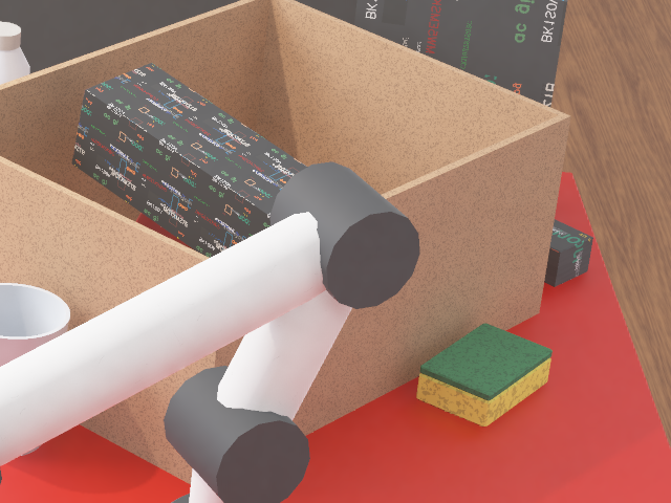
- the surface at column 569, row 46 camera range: 5.1 m
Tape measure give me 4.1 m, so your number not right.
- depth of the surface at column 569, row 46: 4.1 m
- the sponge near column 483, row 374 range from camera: 1.7 m
